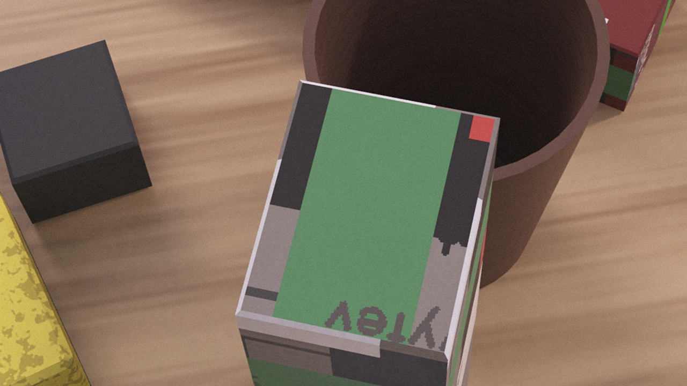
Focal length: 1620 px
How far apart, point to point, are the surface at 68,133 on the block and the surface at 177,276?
roughly 53 millimetres

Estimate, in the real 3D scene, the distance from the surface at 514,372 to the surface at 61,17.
roughly 185 millimetres

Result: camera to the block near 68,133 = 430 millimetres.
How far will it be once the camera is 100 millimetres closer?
330 millimetres

